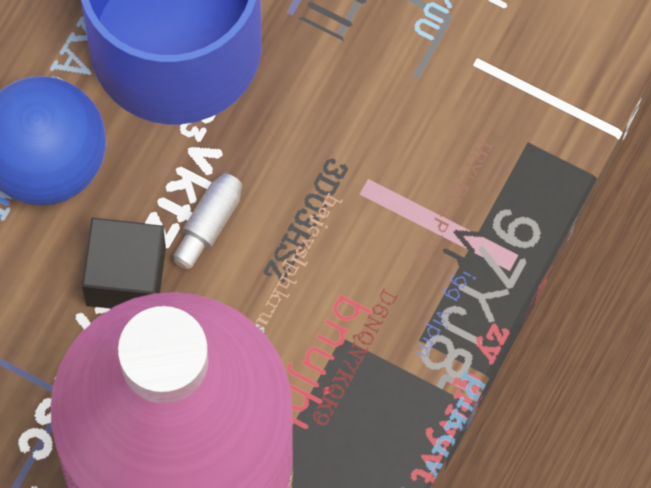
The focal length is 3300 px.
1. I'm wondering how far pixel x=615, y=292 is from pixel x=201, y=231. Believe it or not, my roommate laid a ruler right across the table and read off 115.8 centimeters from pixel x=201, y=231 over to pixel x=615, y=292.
115.8 centimeters.
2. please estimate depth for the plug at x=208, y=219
190.3 centimeters.
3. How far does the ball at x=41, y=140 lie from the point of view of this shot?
186.1 centimeters.
